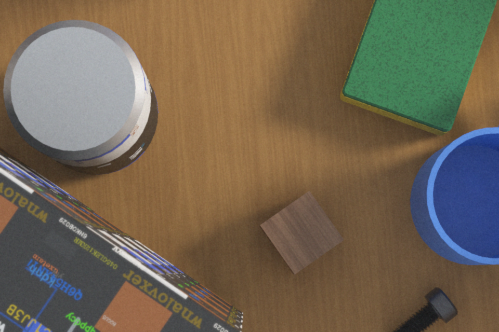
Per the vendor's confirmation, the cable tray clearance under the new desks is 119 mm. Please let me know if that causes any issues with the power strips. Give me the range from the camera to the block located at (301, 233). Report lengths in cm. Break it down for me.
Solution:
Physical size ≈ 3.2 cm
Edges: (276, 250), (326, 215)
Apparent size = √((326 − 276)² + (250 − 215)²) = 61 px
Focal length ≈ 1610 px
Depth = focal length × physical size / apparent size = 1610 × 3.2 / 61 = 84.5 cm
